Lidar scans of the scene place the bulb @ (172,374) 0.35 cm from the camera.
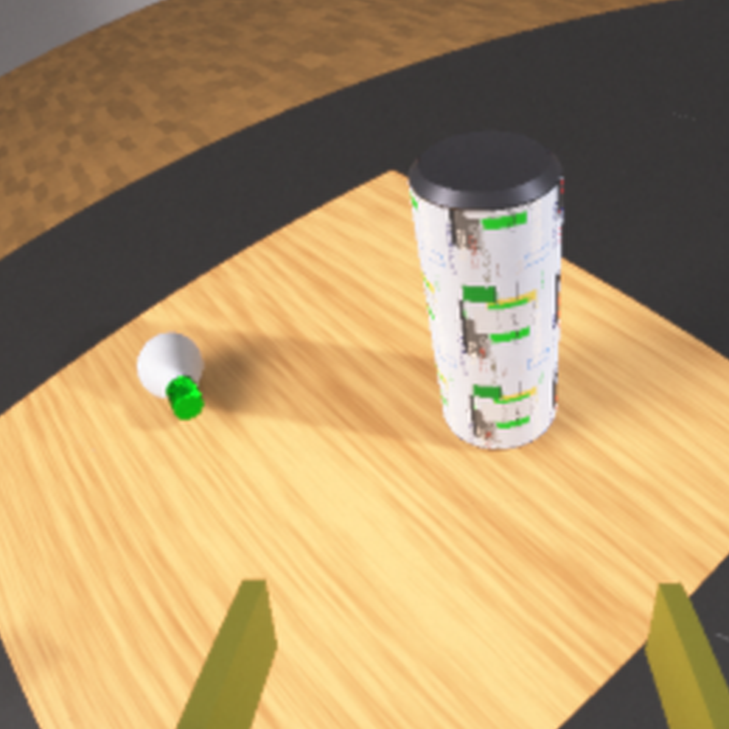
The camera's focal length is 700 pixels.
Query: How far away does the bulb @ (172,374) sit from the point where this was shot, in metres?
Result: It looks closer to 0.349m, so I'd double-check that 0.35 cm.
